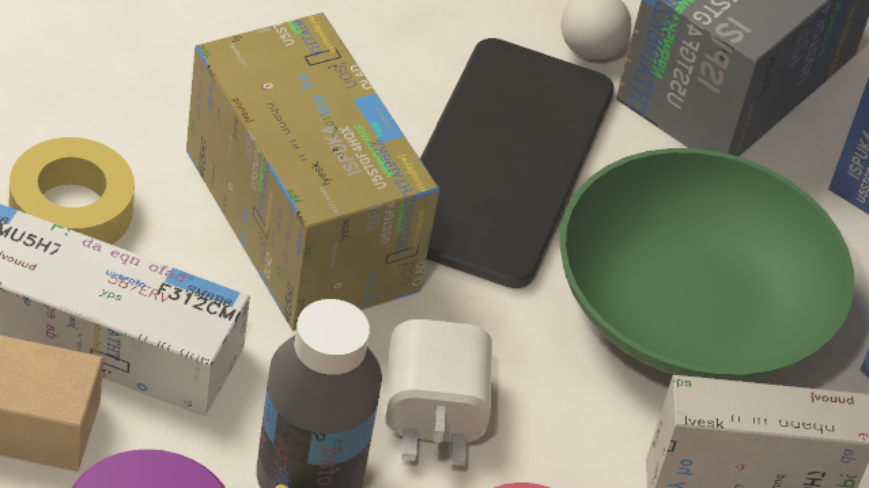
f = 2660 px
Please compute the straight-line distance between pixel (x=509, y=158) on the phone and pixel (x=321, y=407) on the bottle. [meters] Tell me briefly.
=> approx 0.245 m
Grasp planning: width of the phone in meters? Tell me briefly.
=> Approximately 0.074 m.
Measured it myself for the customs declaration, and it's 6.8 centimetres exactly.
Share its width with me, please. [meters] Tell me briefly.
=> 0.068 m wide.
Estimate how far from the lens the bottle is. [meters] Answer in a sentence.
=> The depth is 1.021 m.
